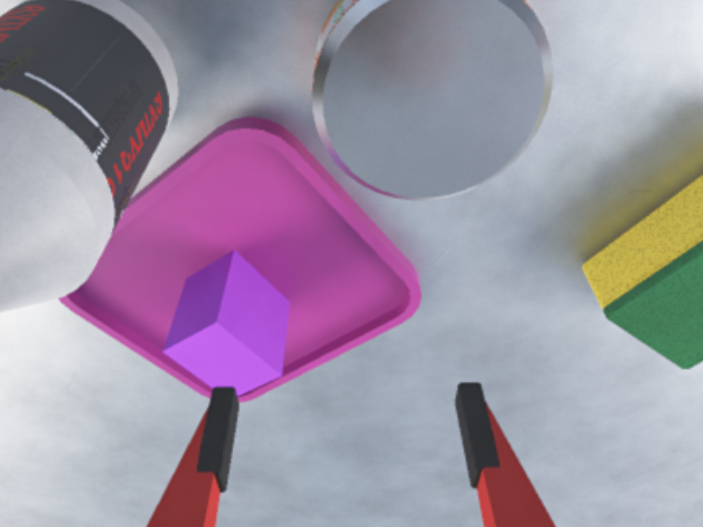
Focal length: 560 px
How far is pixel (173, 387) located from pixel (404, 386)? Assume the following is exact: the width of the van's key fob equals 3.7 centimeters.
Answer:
Pixel (173, 387) and pixel (404, 386) are 14.9 centimeters apart.
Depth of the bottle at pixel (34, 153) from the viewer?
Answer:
The bottle at pixel (34, 153) sits 13.7 centimeters from the camera.
